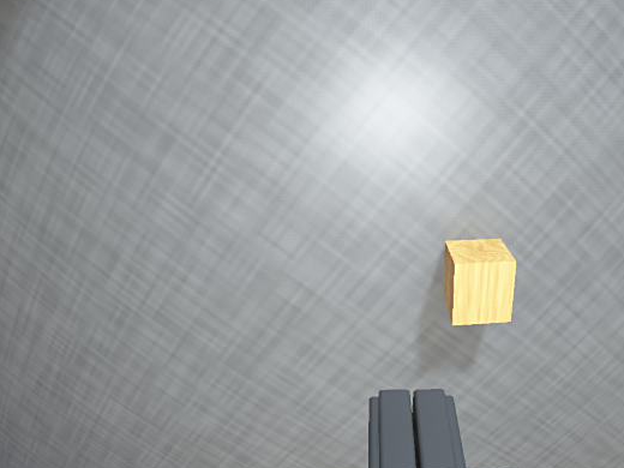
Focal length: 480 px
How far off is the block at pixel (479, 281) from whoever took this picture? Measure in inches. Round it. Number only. 9
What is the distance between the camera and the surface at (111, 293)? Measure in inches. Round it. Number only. 11
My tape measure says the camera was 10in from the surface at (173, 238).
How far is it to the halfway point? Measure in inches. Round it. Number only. 5
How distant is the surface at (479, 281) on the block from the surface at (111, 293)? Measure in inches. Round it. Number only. 8
